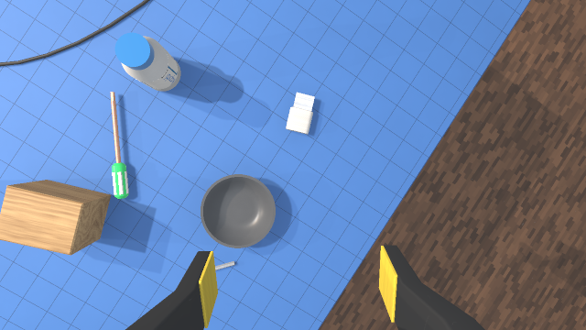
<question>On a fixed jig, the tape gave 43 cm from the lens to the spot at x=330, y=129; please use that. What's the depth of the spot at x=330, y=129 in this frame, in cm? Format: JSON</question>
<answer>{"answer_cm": 43}</answer>
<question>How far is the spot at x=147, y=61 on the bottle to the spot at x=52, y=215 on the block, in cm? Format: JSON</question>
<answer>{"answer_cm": 17}</answer>
